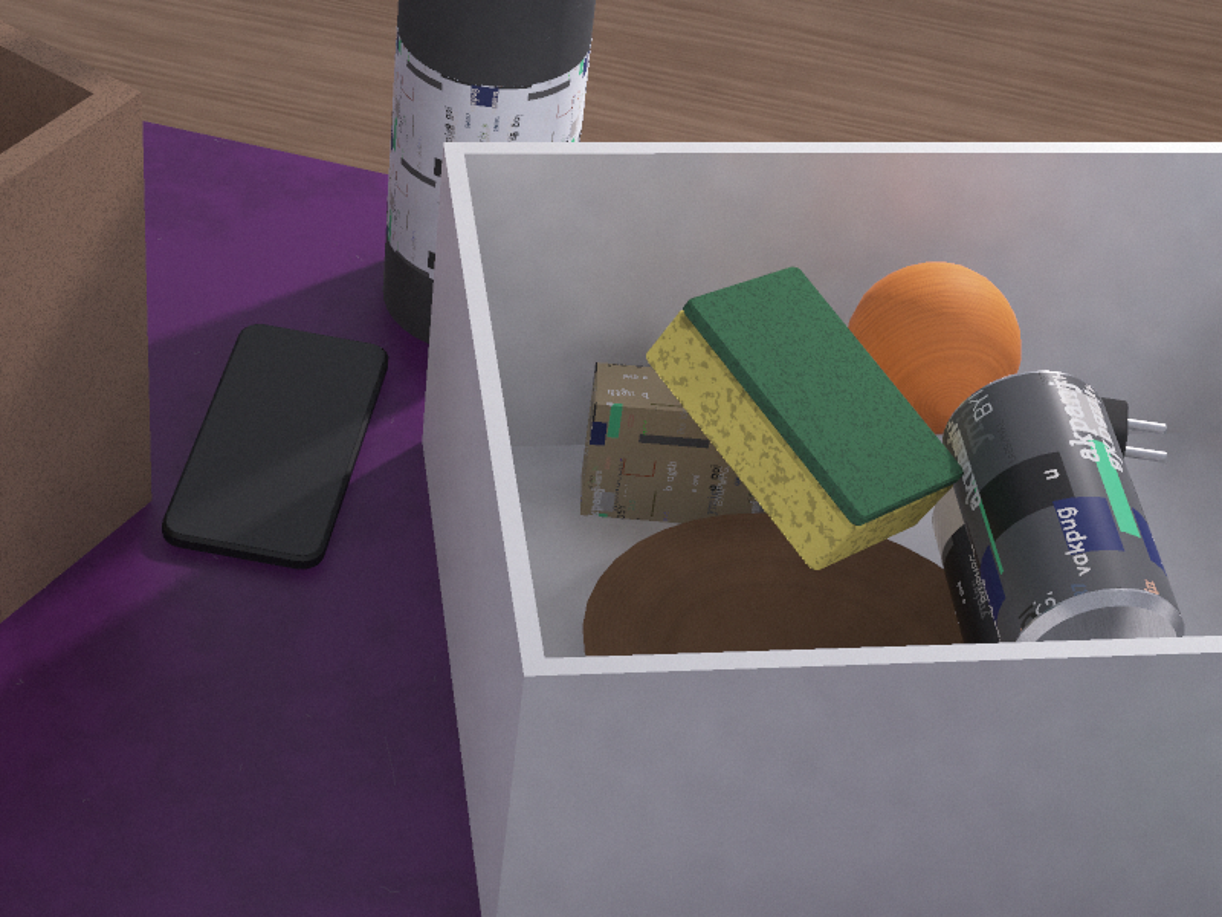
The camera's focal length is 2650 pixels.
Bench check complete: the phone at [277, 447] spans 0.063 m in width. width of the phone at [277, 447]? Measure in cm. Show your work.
Real span = 6.3 cm (given)
No estimate is needed, so the answer is 6.3 cm.
